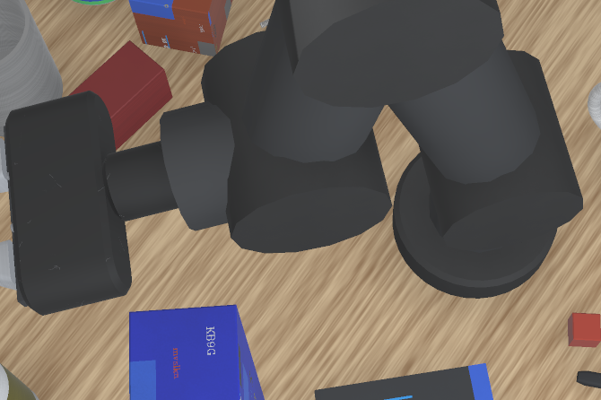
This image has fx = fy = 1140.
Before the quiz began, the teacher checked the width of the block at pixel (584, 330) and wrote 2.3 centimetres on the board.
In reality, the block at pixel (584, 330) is 2.3 centimetres wide.
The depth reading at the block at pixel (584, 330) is 81.9 centimetres.
